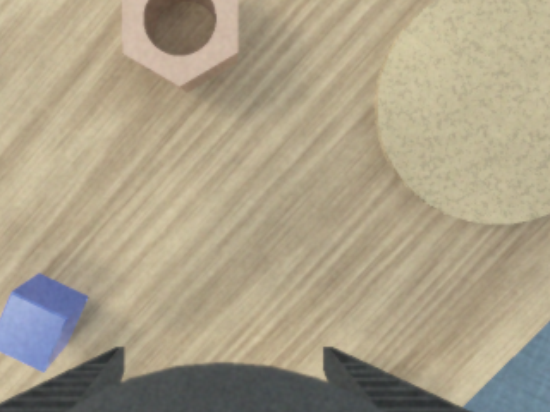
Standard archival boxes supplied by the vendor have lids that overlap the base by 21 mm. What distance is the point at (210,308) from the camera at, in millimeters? 169
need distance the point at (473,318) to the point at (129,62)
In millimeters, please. 164
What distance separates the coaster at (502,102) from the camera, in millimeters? 163
